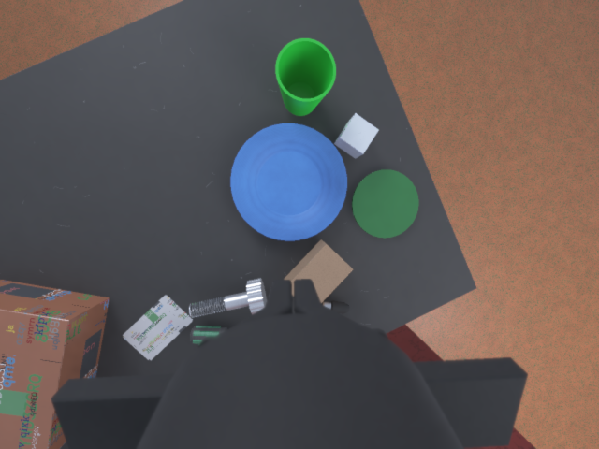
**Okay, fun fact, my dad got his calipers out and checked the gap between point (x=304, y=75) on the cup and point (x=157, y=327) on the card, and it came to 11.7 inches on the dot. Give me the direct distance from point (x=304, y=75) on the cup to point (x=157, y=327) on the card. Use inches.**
11.7 inches

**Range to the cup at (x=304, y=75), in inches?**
10.4 inches

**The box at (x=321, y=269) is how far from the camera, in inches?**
10.3 inches

